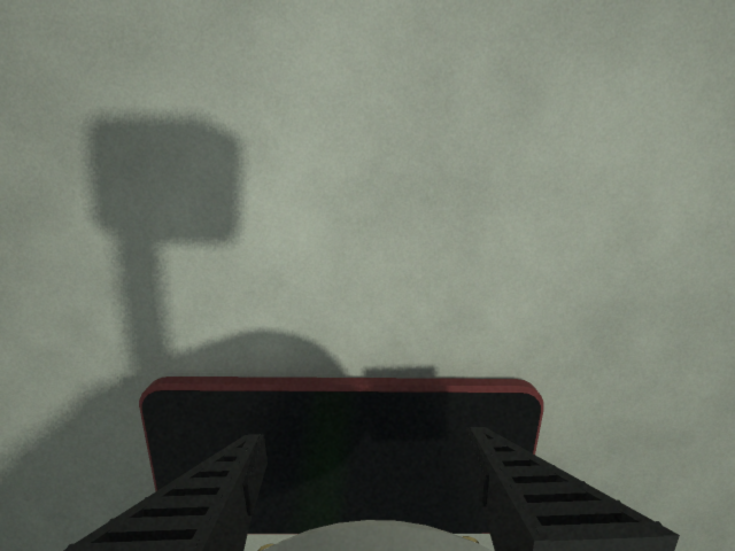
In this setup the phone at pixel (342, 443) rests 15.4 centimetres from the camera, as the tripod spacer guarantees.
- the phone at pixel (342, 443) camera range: 15.4 centimetres
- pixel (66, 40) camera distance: 11.6 centimetres
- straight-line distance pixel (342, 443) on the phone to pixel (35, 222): 13.9 centimetres
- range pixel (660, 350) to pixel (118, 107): 21.8 centimetres
